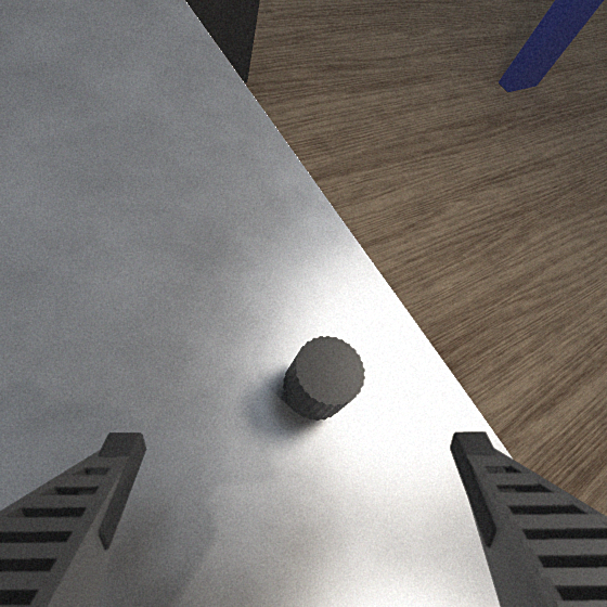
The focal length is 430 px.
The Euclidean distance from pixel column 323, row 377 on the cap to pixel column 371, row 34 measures 1801 millimeters.
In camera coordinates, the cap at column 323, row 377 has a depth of 179 millimeters.
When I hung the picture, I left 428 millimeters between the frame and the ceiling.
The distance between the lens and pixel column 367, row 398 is 208 millimeters.
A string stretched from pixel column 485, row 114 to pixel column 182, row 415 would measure 1708 millimeters.
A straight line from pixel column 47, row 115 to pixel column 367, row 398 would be 234 millimeters long.
